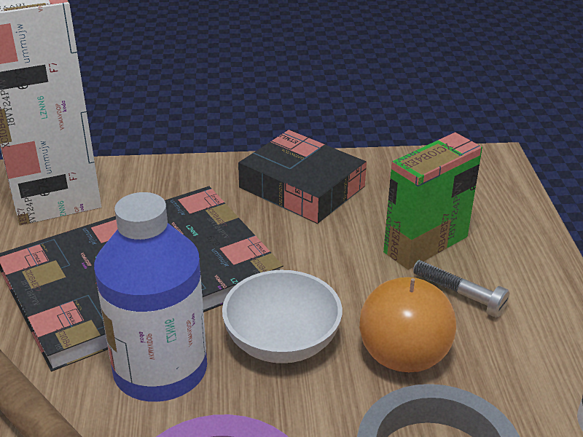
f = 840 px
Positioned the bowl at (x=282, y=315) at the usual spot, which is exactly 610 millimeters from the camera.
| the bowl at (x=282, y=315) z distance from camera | 610 millimeters |
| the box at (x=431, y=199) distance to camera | 630 millimeters |
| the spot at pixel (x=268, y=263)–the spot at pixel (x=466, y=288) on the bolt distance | 149 millimeters |
